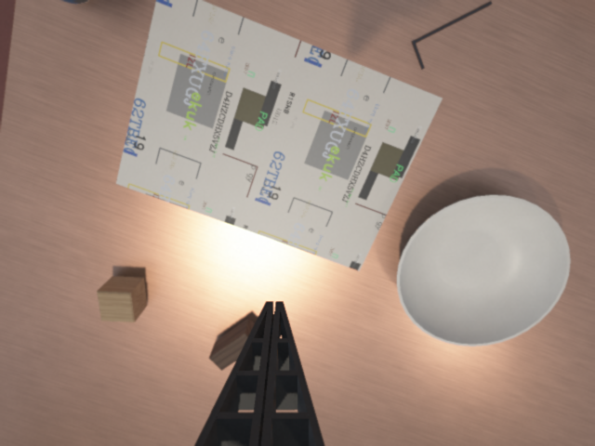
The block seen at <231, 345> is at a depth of 47.7 cm.
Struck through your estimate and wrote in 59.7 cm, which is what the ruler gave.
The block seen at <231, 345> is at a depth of 59.7 cm.
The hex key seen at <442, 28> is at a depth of 47.6 cm.
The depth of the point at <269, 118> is 52.4 cm.
